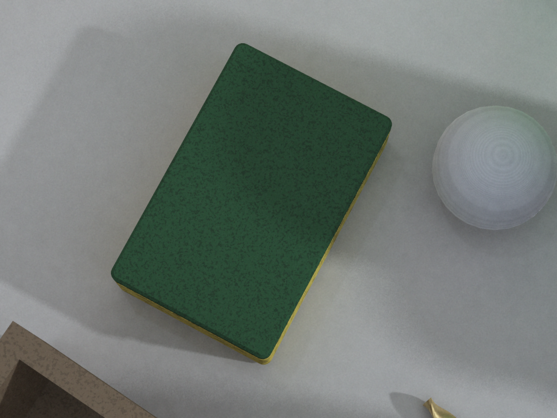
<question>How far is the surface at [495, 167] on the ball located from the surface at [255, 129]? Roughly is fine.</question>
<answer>8cm</answer>
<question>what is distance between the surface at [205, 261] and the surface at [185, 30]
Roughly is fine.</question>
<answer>9cm</answer>
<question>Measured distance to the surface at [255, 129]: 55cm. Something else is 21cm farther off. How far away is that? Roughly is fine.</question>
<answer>76cm</answer>
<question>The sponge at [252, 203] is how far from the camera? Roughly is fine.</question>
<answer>55cm</answer>
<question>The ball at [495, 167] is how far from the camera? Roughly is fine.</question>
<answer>54cm</answer>
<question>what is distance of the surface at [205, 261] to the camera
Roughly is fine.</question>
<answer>54cm</answer>
